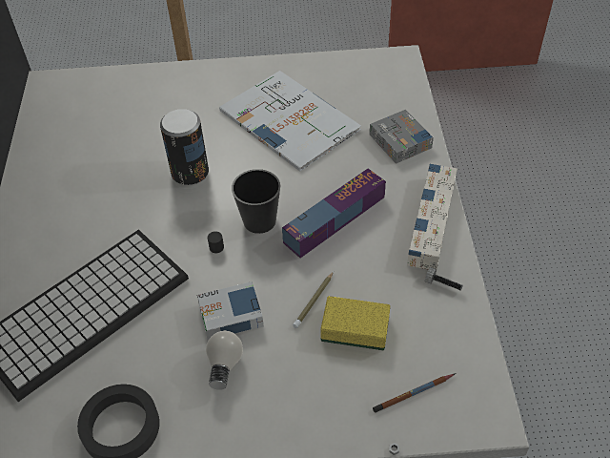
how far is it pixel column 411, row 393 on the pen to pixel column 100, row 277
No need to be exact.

50 centimetres

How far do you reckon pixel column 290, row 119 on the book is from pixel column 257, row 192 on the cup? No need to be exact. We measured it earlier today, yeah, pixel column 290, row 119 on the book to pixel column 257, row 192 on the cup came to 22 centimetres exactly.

22 centimetres

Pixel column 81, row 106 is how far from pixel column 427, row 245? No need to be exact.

75 centimetres

